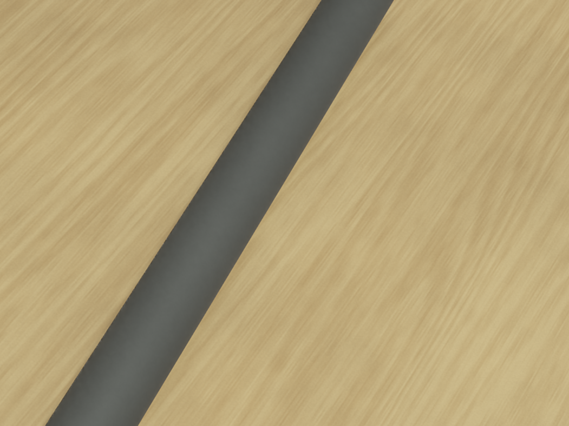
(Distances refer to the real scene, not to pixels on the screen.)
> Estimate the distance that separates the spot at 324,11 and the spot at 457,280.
~121 mm
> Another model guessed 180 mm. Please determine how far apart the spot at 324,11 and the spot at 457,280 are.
~121 mm
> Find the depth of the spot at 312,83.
~741 mm
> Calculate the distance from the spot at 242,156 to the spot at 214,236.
~42 mm
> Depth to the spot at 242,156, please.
~705 mm
